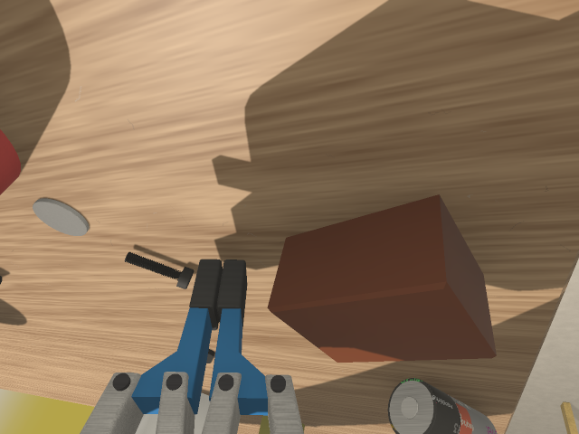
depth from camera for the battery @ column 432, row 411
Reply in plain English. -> It's 192 mm away.
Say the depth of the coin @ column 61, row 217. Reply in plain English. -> Estimated at 149 mm.
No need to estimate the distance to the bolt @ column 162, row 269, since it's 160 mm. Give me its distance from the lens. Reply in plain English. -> The camera is 160 mm from the bolt @ column 162, row 269.
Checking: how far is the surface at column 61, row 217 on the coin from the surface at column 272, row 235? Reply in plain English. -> Straight line: 92 mm.
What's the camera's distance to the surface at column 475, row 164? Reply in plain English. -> 91 mm from the camera.
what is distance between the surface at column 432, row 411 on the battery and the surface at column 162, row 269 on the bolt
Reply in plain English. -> Straight line: 160 mm.
